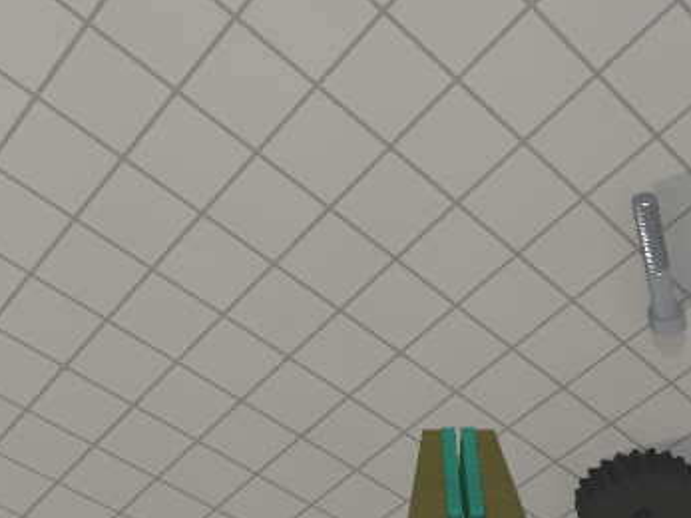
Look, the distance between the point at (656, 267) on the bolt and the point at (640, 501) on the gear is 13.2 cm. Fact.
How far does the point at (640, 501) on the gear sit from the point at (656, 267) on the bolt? 13.2 cm
